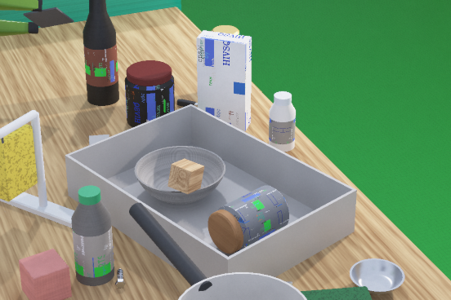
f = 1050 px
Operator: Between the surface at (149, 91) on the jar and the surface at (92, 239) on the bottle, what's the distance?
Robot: 45cm.
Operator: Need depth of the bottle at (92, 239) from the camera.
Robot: 144cm.
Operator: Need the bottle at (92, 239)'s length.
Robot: 15cm.
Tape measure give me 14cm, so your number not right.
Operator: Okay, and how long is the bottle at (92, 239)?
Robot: 14cm.
